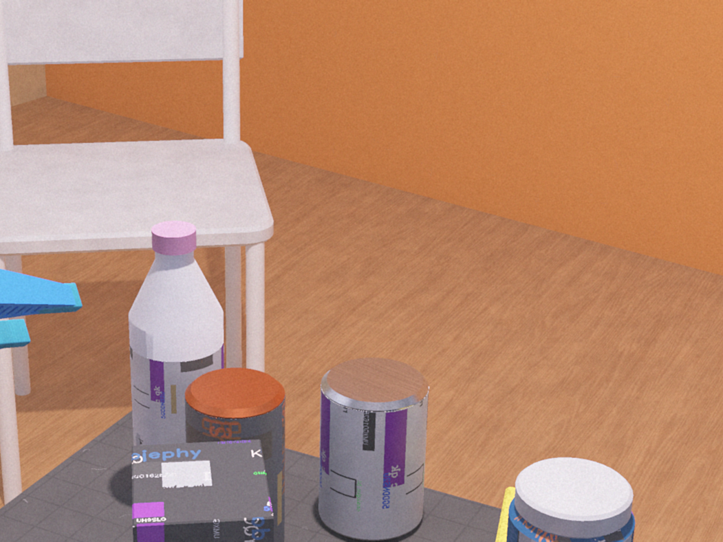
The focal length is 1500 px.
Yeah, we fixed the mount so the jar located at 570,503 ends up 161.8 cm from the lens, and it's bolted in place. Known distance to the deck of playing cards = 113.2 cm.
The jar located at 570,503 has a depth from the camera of 161.8 cm.
